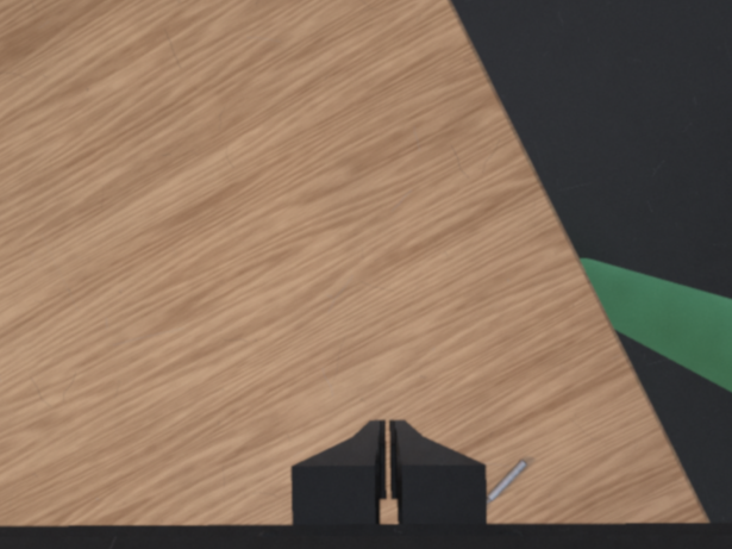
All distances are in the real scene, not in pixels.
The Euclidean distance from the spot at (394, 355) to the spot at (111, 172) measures 0.158 m.
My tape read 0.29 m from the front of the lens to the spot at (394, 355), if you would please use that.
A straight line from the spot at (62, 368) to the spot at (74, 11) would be 0.166 m long.
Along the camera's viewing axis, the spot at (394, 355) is 0.29 m out.
